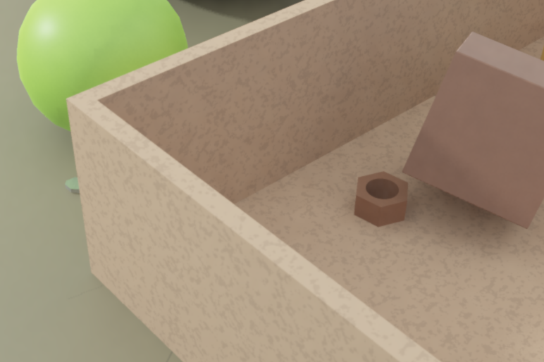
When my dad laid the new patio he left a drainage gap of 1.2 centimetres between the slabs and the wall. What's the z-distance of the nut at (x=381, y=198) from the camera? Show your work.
True size ≈ 1.9 cm
Edge pixels: (355, 196), (407, 201)
Size in pixels = √((407 - 355)² + (201 - 196)²) = 52 px
Focal length ≈ 890 px
Depth = focal length × true size / size in pixels = 890 × 1.9 / 52 = 32.5 cm
